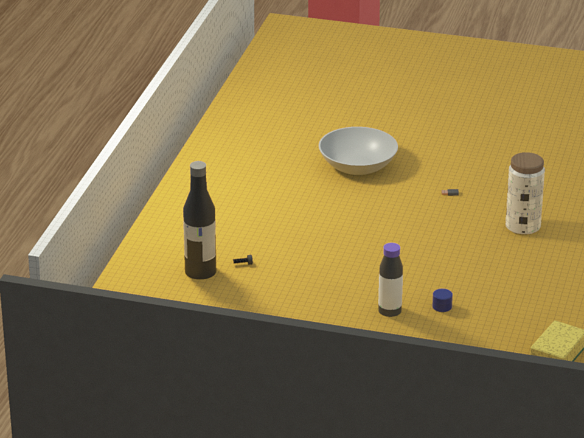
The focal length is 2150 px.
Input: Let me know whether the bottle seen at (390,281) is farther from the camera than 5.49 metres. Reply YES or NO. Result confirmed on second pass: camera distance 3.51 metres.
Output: NO.
